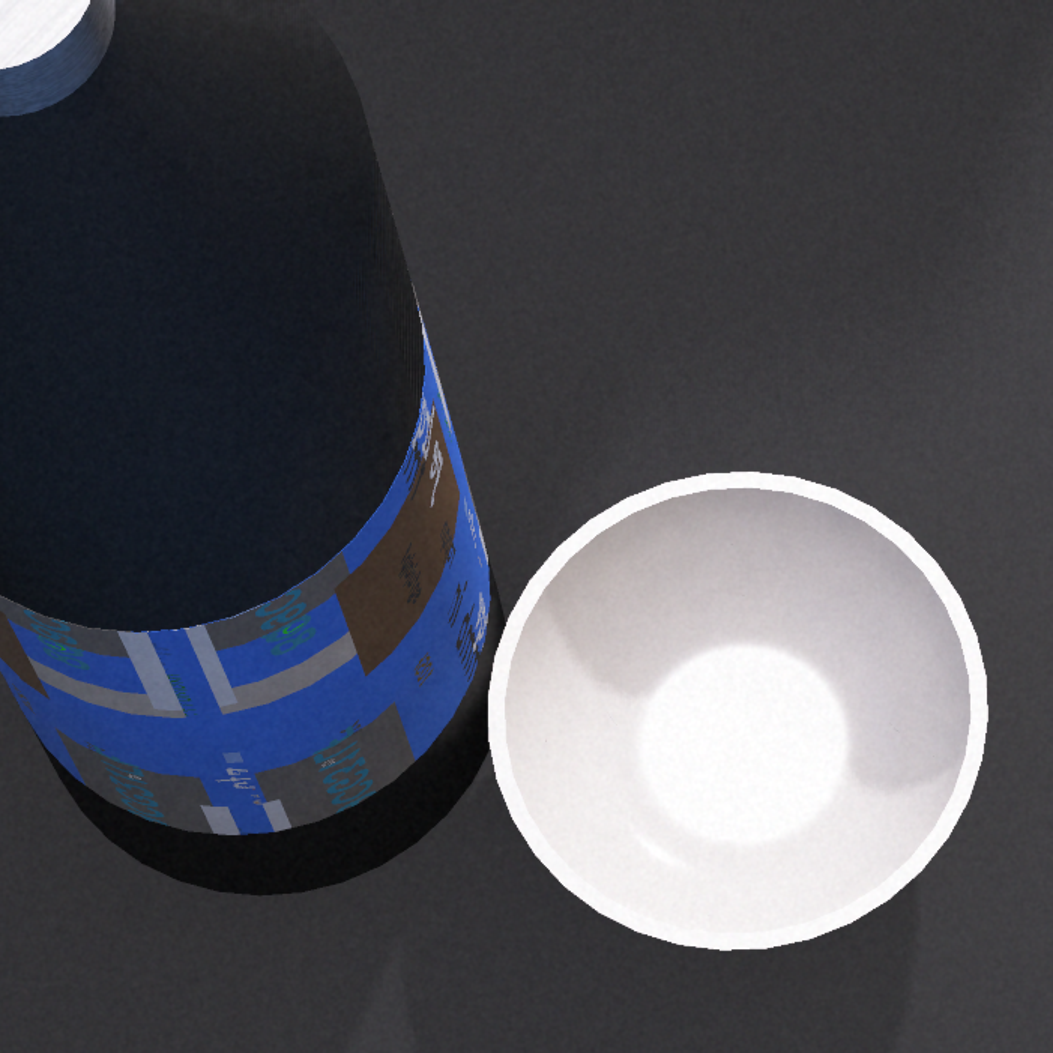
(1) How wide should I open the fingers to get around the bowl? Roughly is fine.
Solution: 0.09 m
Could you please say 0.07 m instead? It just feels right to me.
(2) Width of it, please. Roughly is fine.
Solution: 0.09 m
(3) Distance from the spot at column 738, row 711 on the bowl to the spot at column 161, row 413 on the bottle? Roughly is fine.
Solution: 0.25 m
